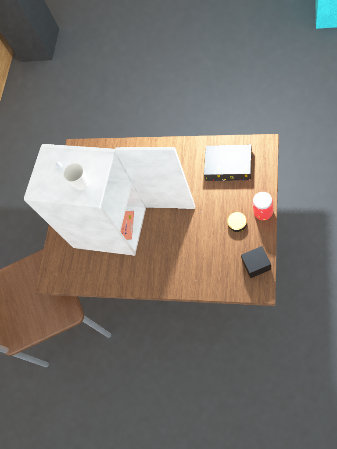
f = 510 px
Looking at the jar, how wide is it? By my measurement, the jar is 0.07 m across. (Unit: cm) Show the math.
Actual span: about 7.0 cm (as stated)
So the width is 7.0 cm.
